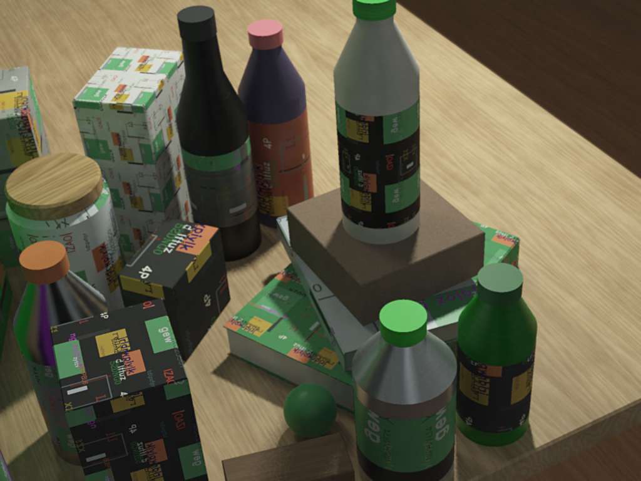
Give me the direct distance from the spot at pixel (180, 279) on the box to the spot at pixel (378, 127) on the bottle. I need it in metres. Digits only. 0.199
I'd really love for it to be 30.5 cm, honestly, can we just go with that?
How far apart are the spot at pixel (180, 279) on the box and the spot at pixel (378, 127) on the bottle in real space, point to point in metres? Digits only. 0.199
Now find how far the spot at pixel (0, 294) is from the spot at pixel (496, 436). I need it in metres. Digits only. 0.432
